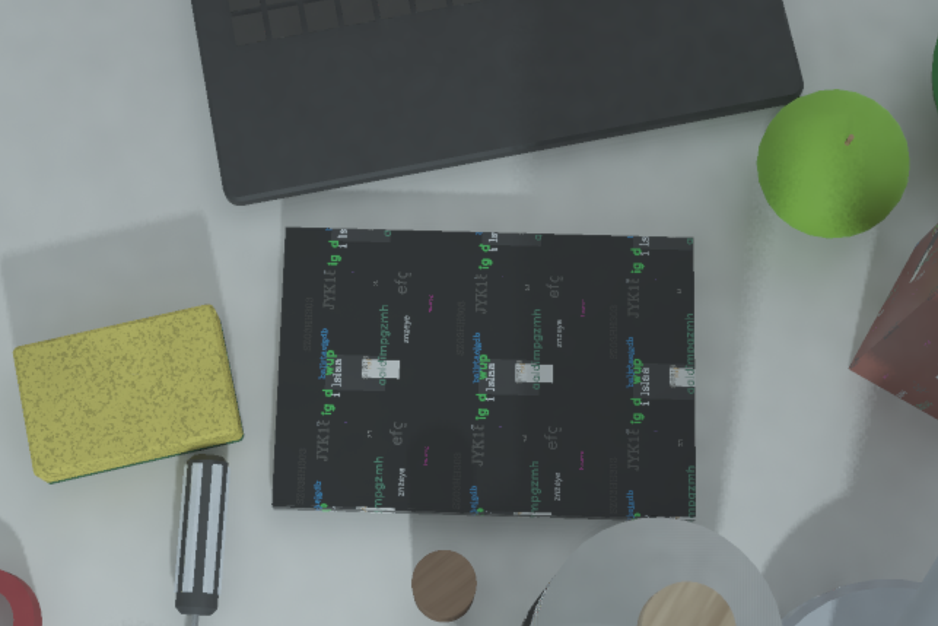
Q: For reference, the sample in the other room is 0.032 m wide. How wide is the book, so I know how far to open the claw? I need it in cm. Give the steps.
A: Distance ≈ 92.2 cm
Opposite edges: (483, 516), (490, 232)
Size in the image = √((490 − 483)² + (516 − 232)²) = 284 px
Focal length ≈ 1880 px
Real size = distance × size in the image ÷ focal length = 92.2 × 284 ÷ 1880 = 13.9 cm
